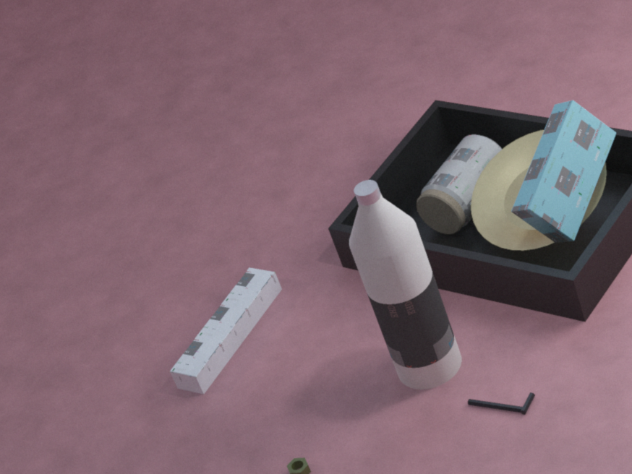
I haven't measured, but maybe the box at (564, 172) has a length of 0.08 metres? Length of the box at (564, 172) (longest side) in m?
0.18 metres
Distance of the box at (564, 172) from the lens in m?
2.53 metres
